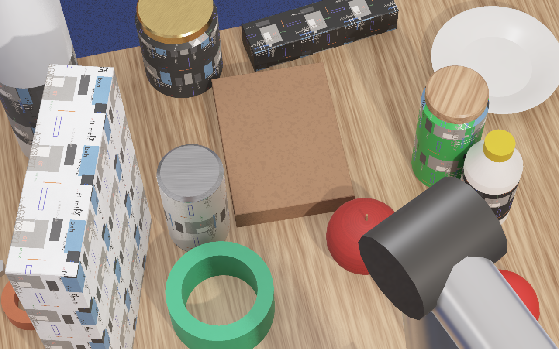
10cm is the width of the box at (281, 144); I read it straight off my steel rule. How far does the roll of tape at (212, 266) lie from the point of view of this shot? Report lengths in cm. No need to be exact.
93

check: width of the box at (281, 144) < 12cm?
Yes

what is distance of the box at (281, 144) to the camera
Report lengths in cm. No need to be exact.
99

